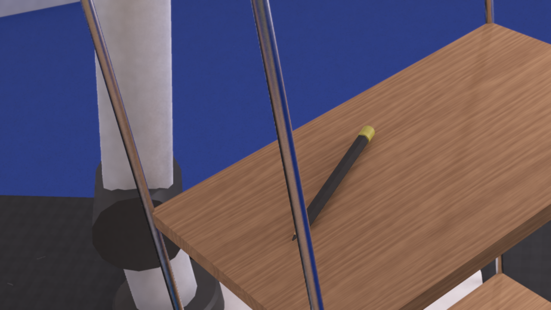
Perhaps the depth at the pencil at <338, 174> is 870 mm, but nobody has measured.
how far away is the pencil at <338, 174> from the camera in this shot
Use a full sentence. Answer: The pencil at <338, 174> sits 731 mm from the camera.
